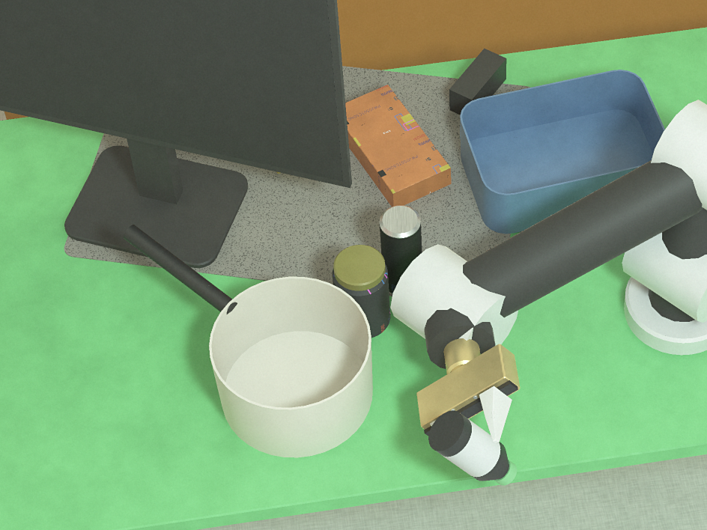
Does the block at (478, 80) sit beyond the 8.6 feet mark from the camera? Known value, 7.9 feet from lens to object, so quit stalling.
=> Nope
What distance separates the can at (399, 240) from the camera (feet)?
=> Approximately 7.1 feet
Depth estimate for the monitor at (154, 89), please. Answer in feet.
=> Approximately 7.1 feet
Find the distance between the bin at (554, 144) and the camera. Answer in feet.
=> Approximately 7.8 feet
